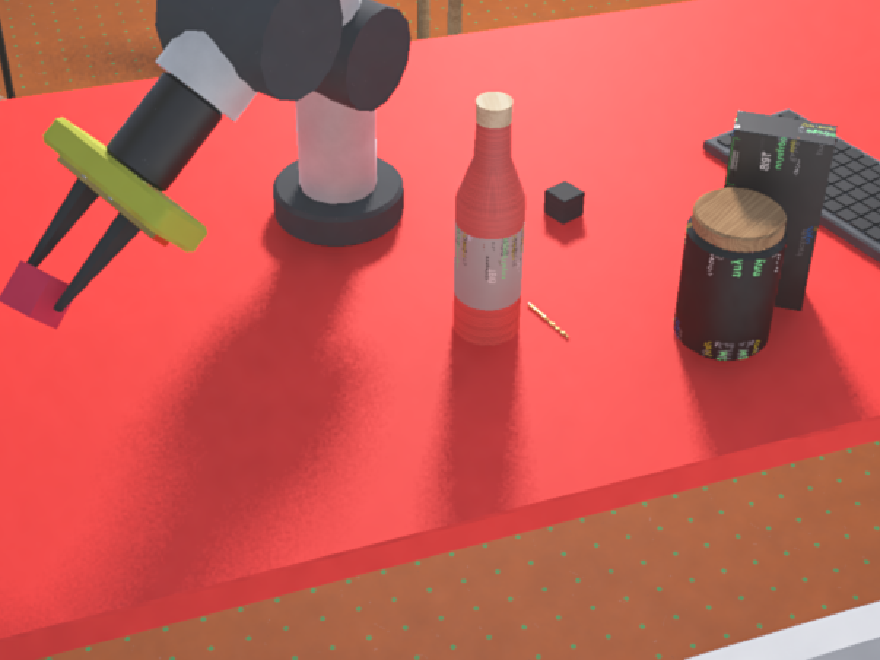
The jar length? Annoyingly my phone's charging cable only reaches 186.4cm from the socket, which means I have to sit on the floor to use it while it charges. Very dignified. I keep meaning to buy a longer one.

15cm.

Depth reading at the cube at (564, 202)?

135.6cm.

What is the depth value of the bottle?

114.5cm.

